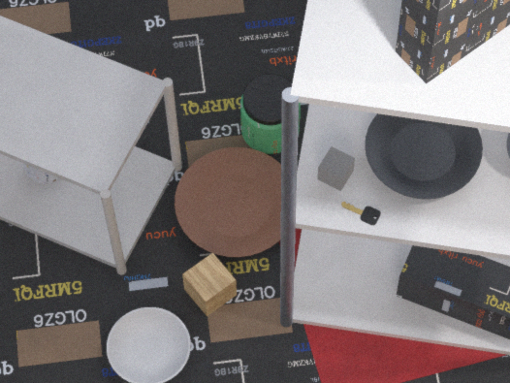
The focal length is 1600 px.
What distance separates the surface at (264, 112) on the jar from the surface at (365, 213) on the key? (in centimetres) 39 cm.
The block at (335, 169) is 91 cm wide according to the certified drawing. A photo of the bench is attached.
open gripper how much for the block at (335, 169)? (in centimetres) About 4 cm, going by the photo. Is 91 cm a typo?
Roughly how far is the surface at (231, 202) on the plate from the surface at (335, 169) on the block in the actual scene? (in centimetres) 41 cm.
